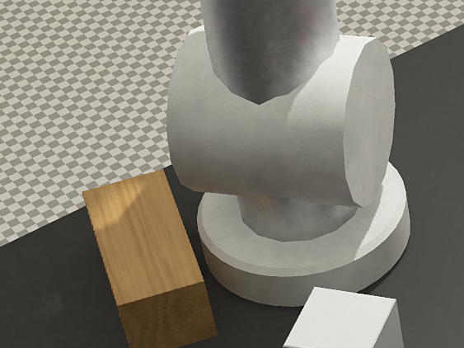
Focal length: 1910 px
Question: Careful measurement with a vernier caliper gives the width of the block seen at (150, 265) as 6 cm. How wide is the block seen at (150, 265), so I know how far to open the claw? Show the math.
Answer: Actual size = 6.0 cm (your figure)
So the width is 6.0 cm.
